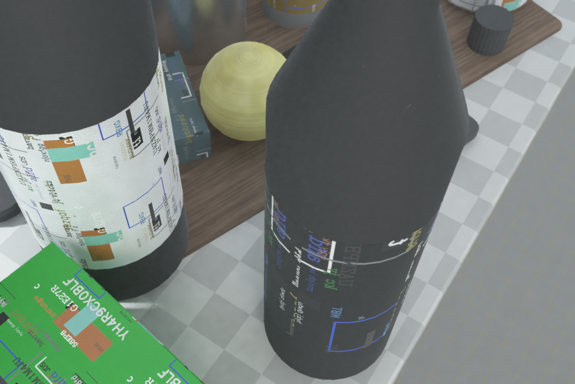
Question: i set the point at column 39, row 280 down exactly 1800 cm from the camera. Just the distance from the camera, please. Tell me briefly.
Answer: About 32.6 cm, going by the photo. Is 1800 cm a typo?

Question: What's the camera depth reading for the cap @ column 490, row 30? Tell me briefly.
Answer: Roughly 51.6 cm.

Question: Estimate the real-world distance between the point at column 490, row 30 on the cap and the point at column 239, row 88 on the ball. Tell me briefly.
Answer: Somewhere around 21.3 cm.

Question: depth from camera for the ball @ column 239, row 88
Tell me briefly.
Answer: 42.8 cm.

